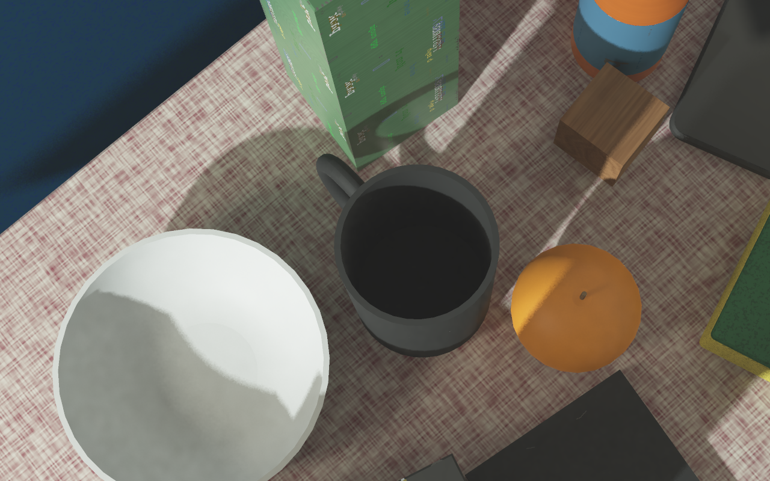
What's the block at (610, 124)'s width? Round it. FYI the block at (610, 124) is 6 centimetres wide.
6 centimetres
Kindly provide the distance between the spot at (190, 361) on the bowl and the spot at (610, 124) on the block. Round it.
36 centimetres
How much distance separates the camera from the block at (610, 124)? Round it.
87 centimetres
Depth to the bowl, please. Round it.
89 centimetres
